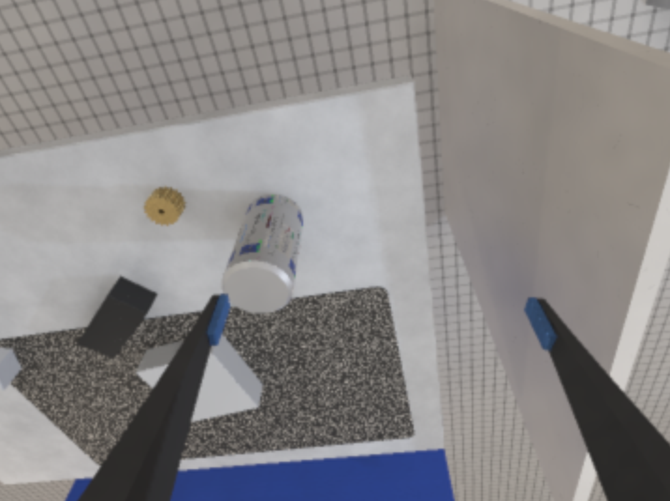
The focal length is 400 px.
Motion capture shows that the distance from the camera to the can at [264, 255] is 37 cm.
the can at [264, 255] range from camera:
37 cm
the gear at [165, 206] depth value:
44 cm
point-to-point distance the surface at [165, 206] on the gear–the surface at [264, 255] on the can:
15 cm
